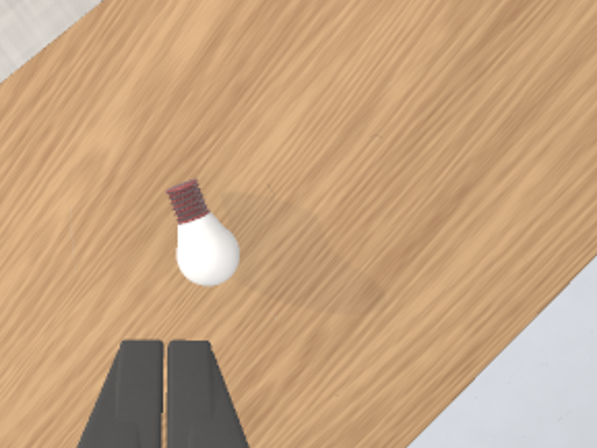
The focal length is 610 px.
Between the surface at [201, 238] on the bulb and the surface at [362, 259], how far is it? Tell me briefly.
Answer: Approximately 7cm.
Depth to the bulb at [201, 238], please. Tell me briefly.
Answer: Roughly 22.8cm from the viewpoint.
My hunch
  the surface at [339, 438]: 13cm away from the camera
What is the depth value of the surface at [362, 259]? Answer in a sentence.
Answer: The camera is 26.1cm from the surface at [362, 259].
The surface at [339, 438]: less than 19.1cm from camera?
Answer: No
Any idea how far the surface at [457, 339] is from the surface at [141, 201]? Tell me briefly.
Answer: Just about 14.4cm.
